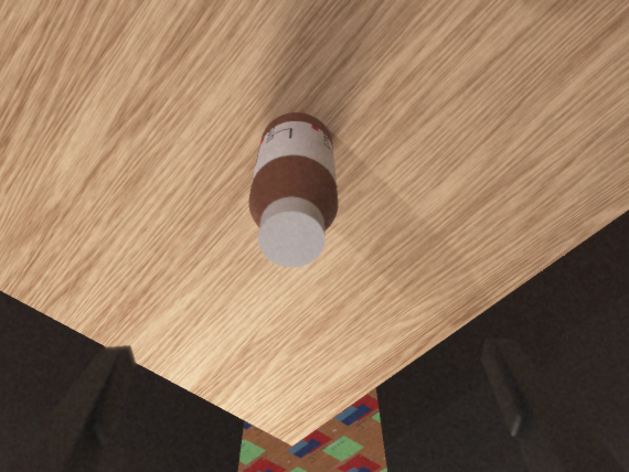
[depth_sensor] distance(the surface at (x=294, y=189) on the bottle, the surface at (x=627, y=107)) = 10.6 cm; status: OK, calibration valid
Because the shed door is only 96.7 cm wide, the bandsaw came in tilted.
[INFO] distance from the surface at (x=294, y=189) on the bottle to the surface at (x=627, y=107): 10.6 cm.
